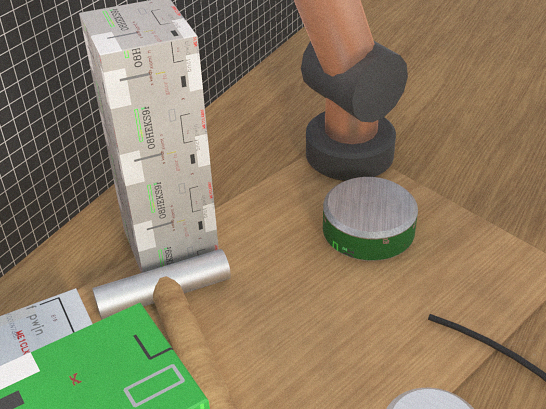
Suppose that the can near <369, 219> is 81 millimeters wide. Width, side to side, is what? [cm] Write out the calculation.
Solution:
Actual size ≈ 8.1 cm (your figure)
No estimate is needed, so the answer is 8.1 cm.
